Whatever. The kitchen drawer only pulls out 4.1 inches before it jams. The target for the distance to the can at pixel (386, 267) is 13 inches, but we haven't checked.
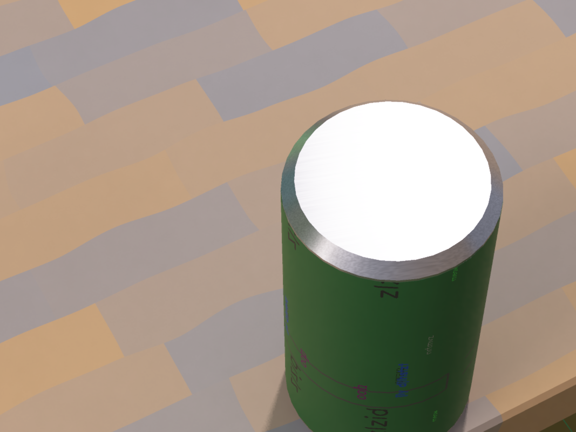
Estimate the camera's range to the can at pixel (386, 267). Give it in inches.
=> 17.7
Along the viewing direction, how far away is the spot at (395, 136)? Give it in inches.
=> 18.7
